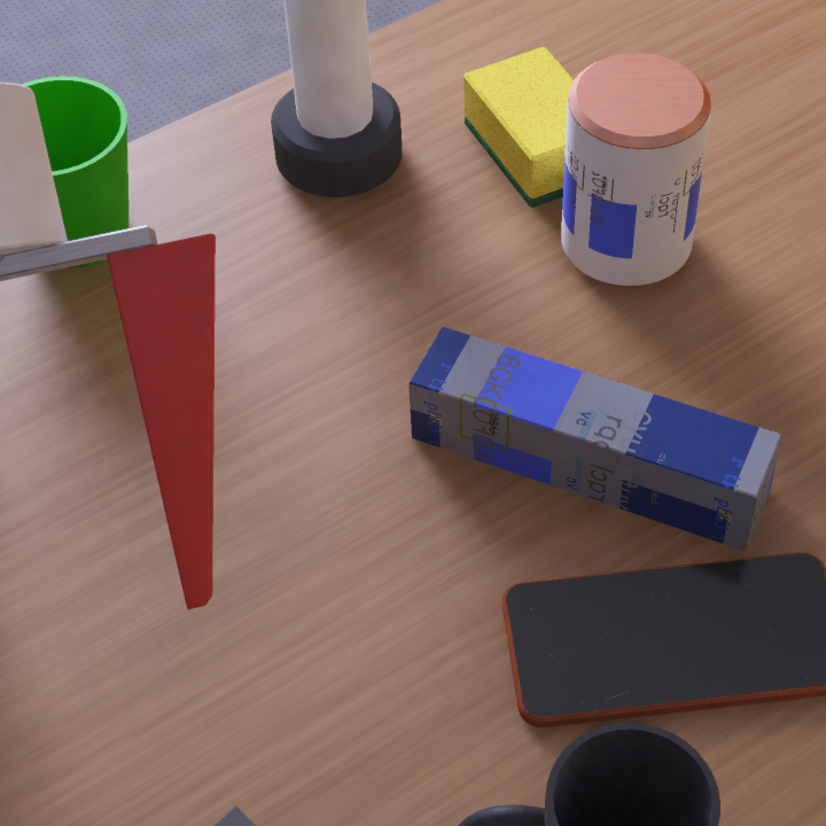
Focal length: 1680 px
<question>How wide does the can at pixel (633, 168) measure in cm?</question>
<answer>7.2cm</answer>
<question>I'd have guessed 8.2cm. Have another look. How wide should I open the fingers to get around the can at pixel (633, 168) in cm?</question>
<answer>7.2cm</answer>
